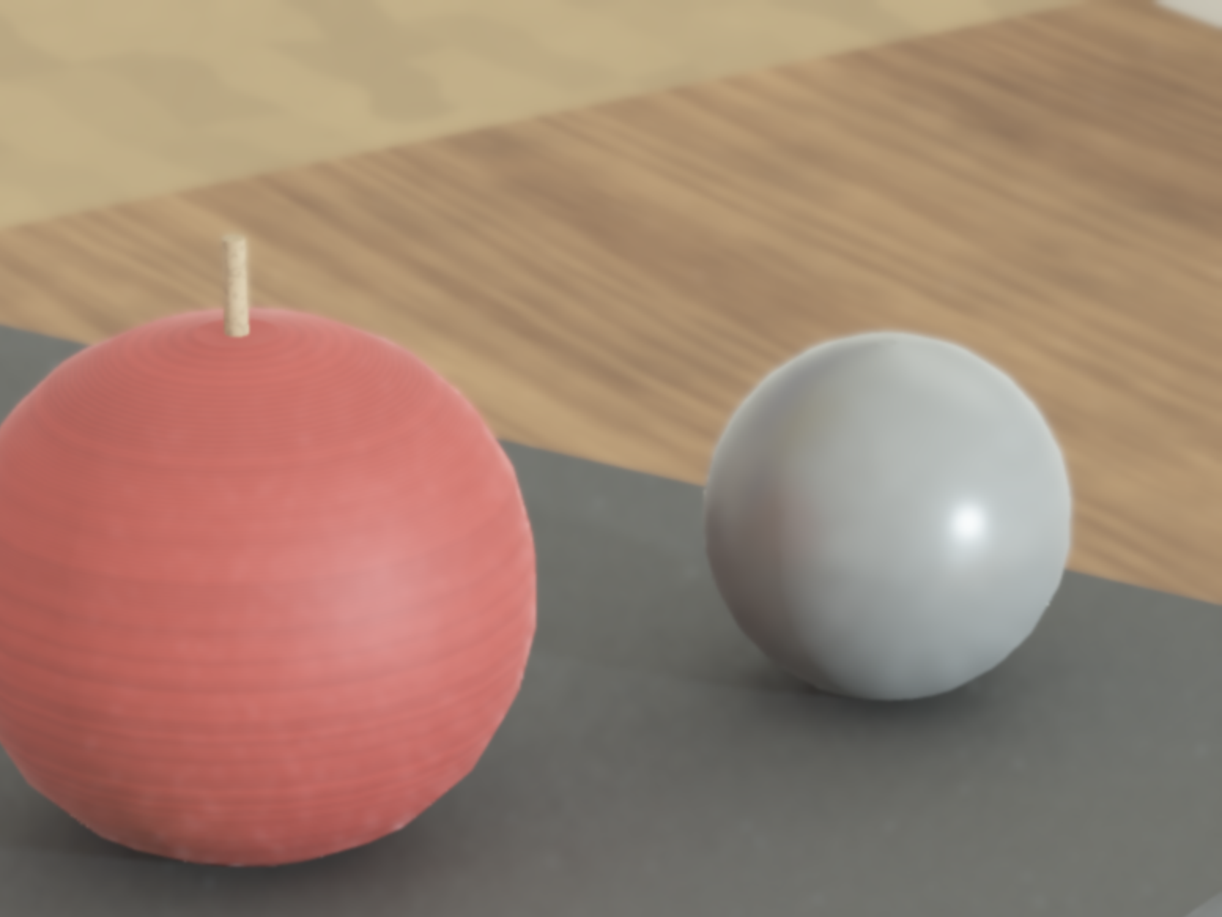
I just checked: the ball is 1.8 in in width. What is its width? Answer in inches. 1.8 in
